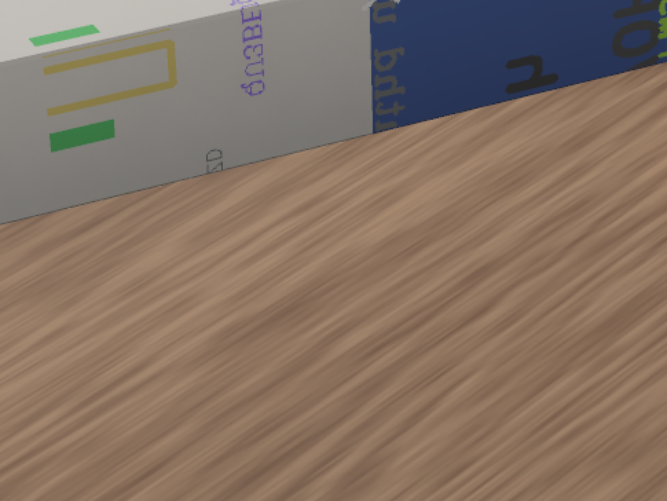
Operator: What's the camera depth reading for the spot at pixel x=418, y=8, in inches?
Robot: 22.6
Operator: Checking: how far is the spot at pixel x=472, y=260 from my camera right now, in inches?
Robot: 21.1
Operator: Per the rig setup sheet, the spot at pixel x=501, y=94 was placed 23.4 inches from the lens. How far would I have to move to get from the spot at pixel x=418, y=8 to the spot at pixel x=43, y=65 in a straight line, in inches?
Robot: 3.4
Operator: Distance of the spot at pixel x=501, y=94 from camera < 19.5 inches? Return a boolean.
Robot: false
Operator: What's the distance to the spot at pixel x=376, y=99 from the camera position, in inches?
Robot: 22.9
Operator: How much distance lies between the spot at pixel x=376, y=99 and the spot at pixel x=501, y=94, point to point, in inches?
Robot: 1.3
